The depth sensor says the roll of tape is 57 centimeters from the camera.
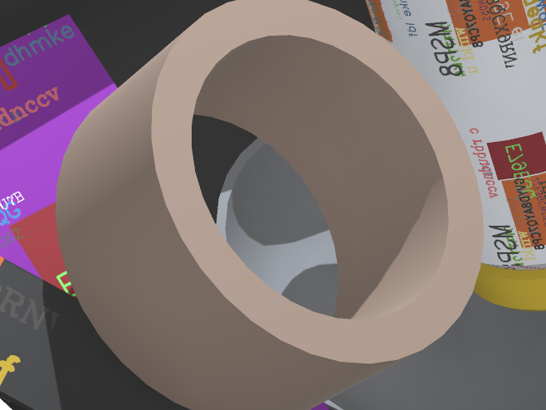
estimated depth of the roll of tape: 57 centimeters
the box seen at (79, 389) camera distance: 54 centimeters
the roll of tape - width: 11 centimeters
